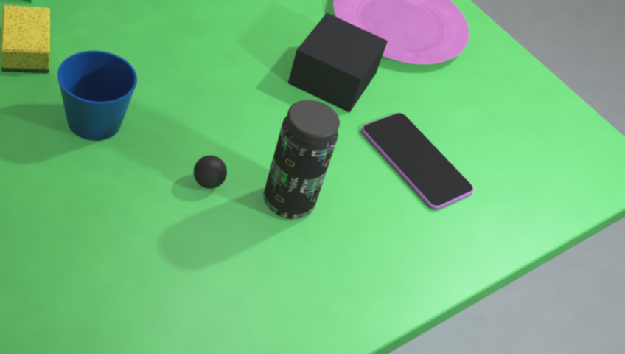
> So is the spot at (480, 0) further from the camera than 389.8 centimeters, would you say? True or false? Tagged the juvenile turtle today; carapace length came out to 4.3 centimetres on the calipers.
False.
